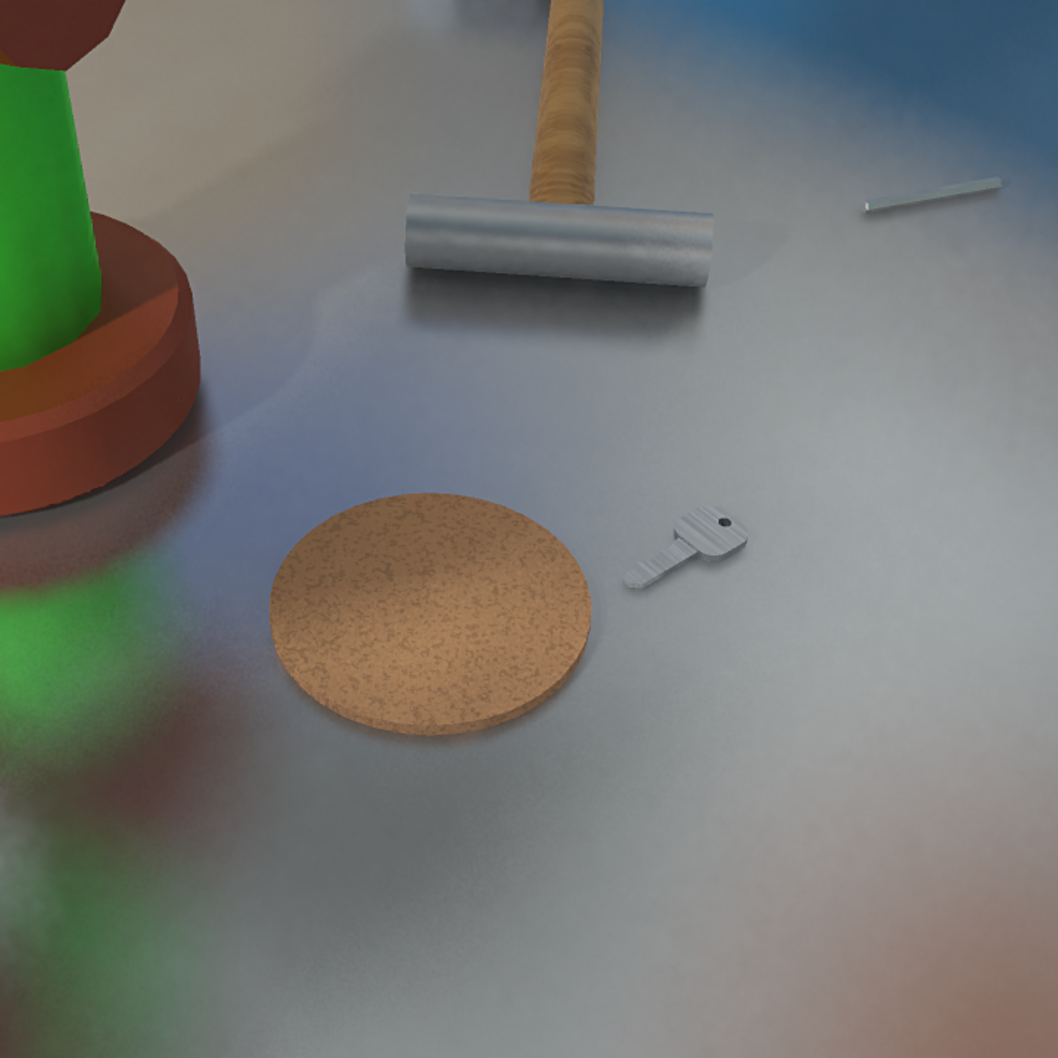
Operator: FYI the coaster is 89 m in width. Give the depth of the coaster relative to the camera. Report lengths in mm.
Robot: 397 mm
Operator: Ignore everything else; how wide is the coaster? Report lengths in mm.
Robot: About 89 mm, going by the photo. Is 89 m a typo?
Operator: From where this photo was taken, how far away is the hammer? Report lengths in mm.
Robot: 524 mm
